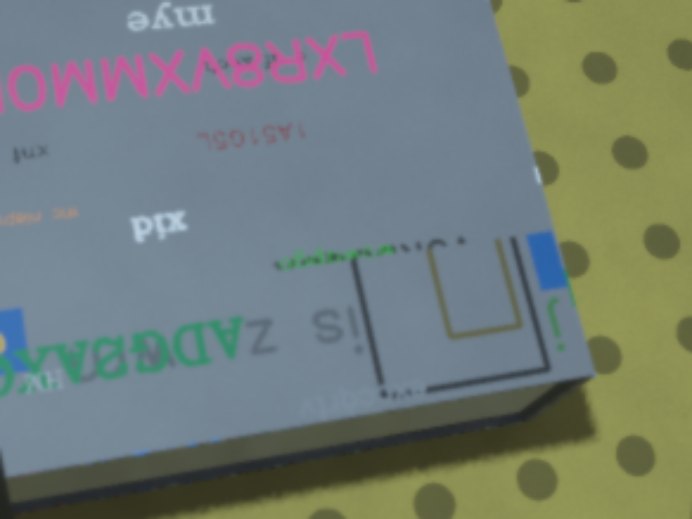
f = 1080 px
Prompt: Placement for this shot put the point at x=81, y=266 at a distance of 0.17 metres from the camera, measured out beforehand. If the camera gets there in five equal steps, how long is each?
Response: 0.034 metres

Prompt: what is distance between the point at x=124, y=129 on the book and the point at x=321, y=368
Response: 0.052 metres

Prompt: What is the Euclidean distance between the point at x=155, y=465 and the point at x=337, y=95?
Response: 0.071 metres

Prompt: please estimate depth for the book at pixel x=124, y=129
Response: 0.18 metres

